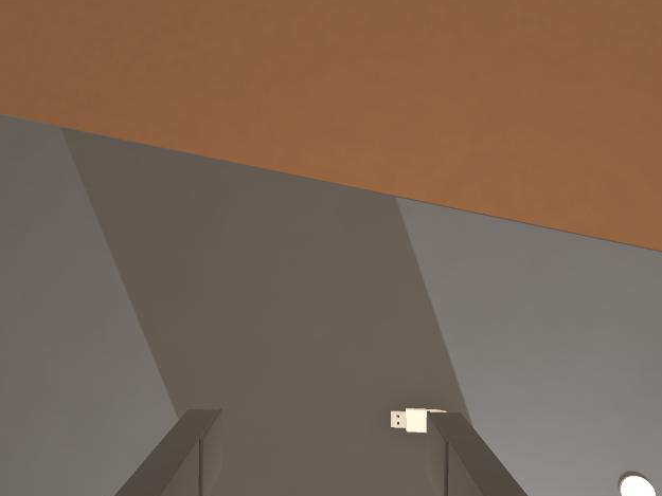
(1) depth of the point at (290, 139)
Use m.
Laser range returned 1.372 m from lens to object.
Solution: 1.372
